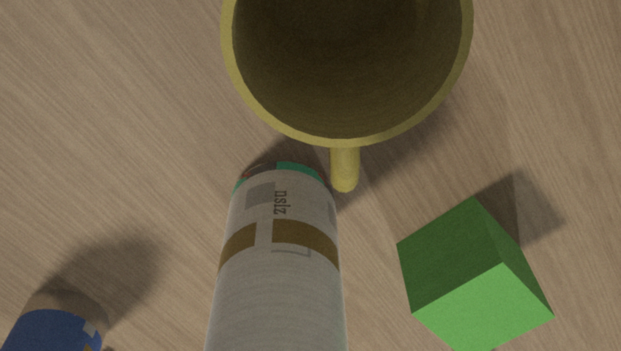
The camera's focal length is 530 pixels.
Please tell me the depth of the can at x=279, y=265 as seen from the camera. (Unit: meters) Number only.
0.196
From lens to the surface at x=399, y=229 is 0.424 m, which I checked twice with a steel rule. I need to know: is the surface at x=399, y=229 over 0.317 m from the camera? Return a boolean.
True
